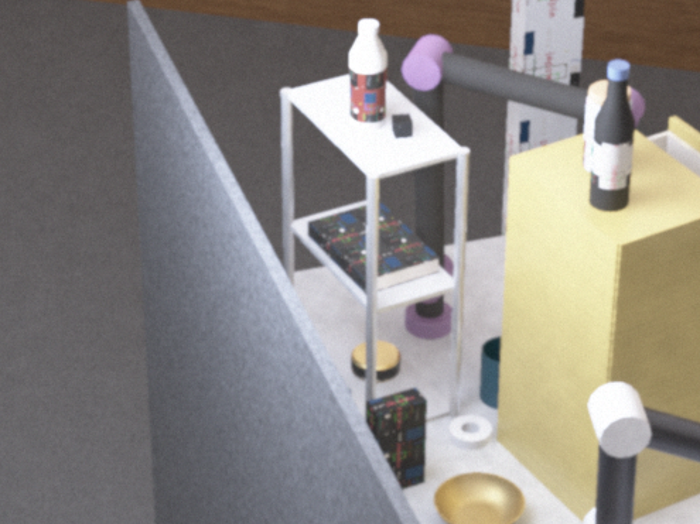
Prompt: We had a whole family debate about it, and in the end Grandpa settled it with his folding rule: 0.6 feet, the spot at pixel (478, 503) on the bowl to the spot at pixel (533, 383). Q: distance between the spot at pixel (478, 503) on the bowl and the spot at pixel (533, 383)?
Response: It's 0.6 feet, as stated.

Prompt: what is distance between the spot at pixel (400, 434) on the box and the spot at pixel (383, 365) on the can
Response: Straight line: 0.8 feet.

